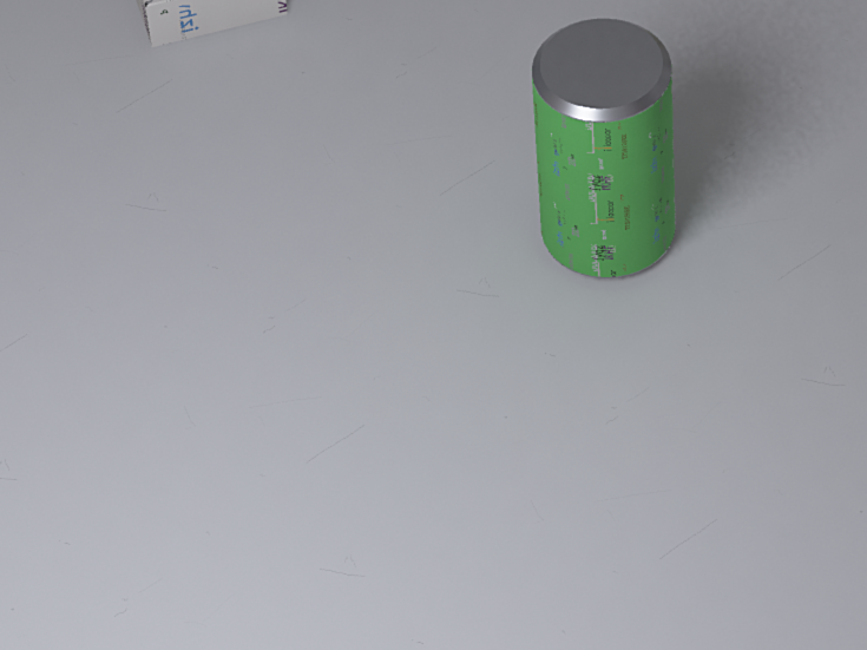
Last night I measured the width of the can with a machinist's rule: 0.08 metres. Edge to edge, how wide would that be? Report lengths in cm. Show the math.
Actual size ≈ 8.0 cm, as given
So the width is 8.0 cm.
